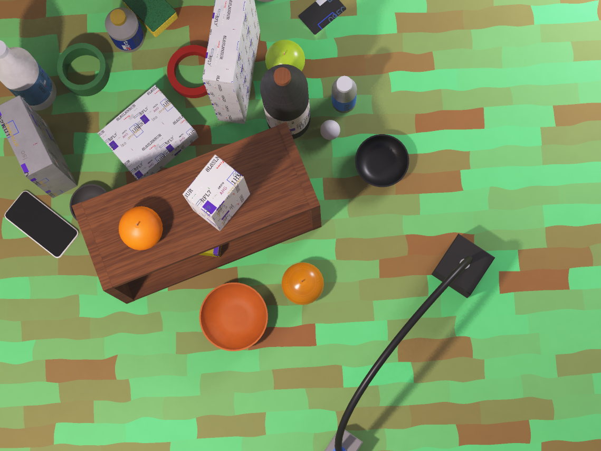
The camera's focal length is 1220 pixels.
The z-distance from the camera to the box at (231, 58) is 2.17 m.
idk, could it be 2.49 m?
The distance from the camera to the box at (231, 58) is 2.17 m.
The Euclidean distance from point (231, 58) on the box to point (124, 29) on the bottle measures 0.33 m.
